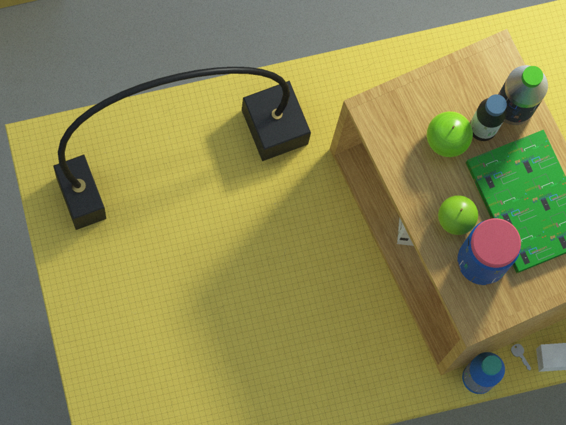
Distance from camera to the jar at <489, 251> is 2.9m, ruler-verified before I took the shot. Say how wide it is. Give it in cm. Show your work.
Depth ≈ 290.0 cm (from the question)
Edges: (468, 235), (509, 268)
Size in the image = sqrt((509 - 468)^2 + (268 - 235)^2) = 53 px
Focal length ≈ 1830 px
Physical size = depth * size in the image / focal length = 290.0 * 53 / 1830 = 8.4 cm
